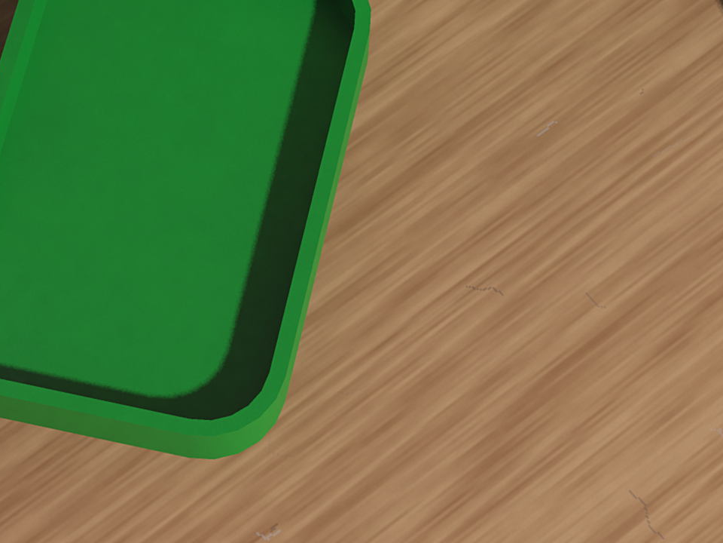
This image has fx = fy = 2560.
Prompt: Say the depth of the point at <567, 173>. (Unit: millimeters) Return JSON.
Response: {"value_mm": 804}

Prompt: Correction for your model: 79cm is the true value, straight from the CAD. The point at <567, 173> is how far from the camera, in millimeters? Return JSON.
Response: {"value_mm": 790}

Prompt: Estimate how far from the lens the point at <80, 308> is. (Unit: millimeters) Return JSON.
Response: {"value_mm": 763}

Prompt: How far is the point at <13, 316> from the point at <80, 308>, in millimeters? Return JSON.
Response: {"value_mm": 20}

